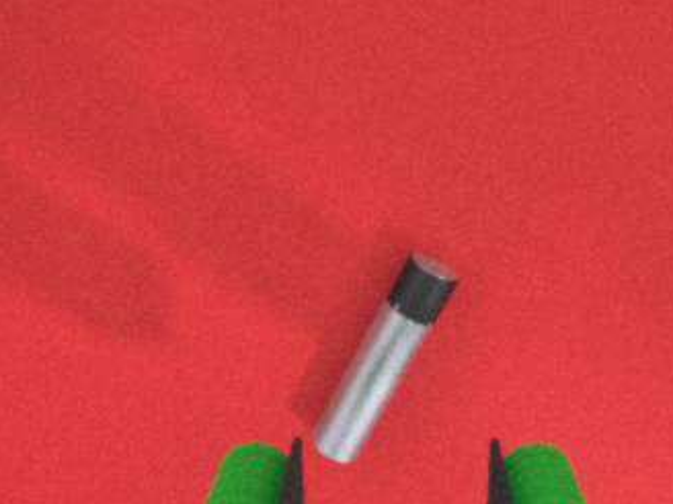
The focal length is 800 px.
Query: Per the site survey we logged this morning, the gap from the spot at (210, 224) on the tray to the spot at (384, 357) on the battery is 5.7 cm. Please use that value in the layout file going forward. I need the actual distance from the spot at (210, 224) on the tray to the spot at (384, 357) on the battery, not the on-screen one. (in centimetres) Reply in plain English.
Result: It comes to 5.7 cm.
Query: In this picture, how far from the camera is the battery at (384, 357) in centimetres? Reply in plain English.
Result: That's 20.6 cm.
